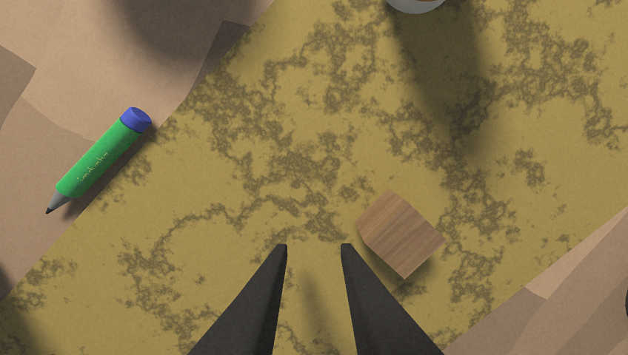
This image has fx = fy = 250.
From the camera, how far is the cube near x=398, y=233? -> 5.5 inches
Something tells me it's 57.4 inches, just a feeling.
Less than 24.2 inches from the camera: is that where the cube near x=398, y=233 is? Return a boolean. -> True
